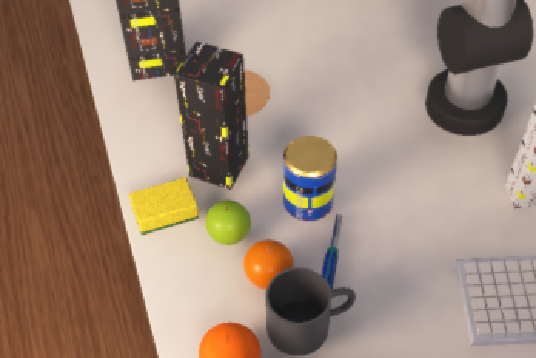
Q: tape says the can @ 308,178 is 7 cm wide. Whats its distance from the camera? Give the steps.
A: True size = 7.0 cm (from the question)
Opposite edges: (284, 178), (335, 178)
Size in the image = 335 - 284 = 51 px
Focal length ~ 800 px
Depth = focal length * true size / size in the image = 800 * 7.0 / 51 = 109.8 cm
